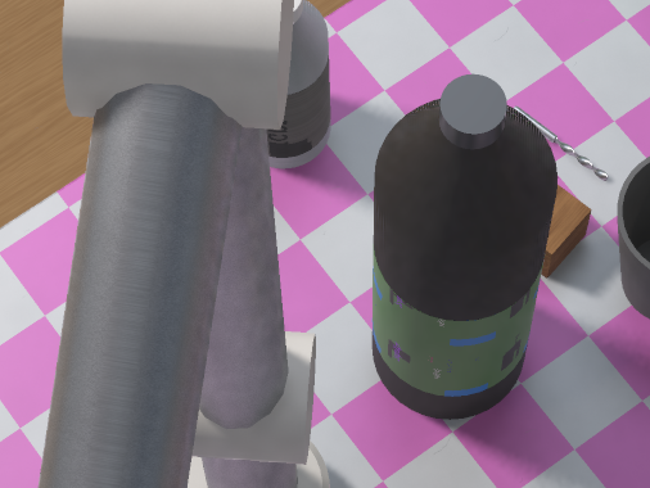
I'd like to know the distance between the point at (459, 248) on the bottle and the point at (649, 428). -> around 26.7 centimeters
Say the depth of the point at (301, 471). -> around 123.8 centimeters
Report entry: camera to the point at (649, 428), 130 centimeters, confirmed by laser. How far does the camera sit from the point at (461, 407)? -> around 128.6 centimeters
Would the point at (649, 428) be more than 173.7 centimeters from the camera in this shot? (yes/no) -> no
